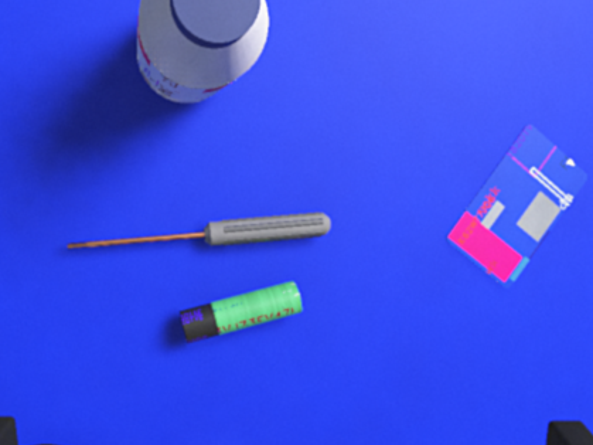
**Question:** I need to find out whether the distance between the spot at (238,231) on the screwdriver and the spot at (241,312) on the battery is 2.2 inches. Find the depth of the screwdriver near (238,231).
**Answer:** 13.2 inches

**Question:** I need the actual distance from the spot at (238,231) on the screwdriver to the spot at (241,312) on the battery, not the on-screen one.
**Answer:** 1.7 inches

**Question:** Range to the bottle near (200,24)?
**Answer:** 8.3 inches

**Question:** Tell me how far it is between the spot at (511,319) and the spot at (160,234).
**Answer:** 8.7 inches

